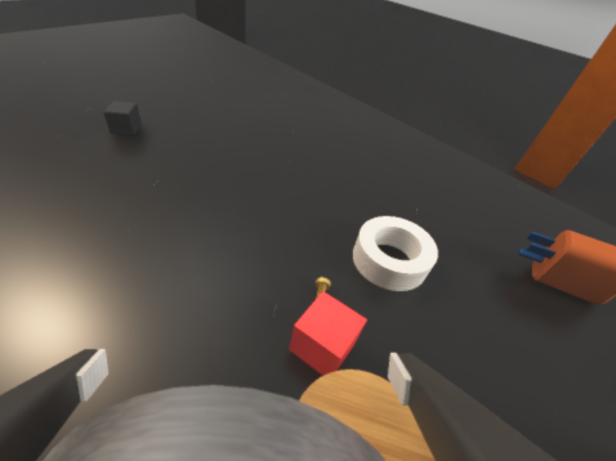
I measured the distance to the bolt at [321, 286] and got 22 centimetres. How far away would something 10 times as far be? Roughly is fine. 220 centimetres
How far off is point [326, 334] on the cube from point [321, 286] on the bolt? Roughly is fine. 5 centimetres
